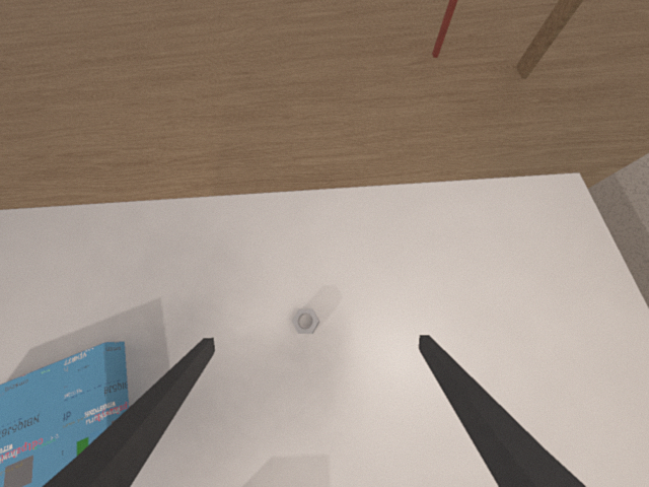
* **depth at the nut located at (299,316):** 25.6cm
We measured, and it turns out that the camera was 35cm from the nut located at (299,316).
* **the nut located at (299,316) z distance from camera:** 35cm
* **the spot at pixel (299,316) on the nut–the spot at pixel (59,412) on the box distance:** 33.7cm
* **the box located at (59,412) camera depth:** 30.9cm
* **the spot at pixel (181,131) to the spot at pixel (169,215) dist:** 220.5cm
